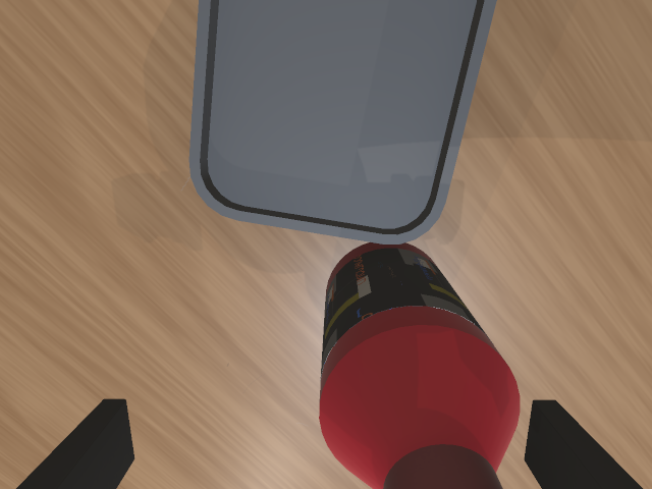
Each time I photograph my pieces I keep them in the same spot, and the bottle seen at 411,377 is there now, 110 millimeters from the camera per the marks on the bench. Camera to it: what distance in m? 0.11 meters
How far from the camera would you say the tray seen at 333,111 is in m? ~0.187 meters
